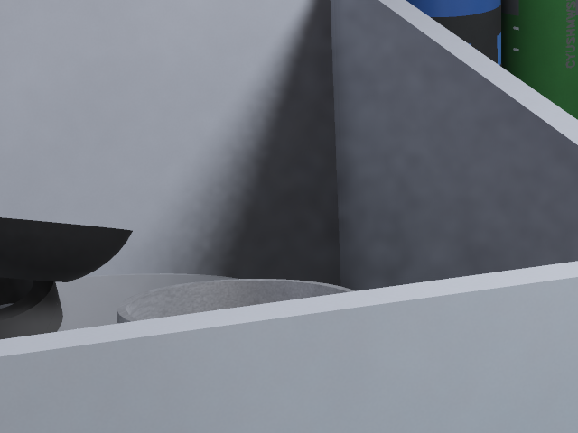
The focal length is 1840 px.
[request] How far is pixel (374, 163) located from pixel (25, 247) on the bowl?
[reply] approx 6.5 inches
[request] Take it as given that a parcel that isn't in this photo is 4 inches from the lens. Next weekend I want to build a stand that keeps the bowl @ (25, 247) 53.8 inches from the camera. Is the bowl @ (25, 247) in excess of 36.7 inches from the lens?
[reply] no
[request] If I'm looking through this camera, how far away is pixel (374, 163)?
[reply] Its depth is about 31 inches.
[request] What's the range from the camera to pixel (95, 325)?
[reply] 31.3 inches from the camera.
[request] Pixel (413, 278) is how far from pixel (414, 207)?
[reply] Around 1.3 inches, point to point.
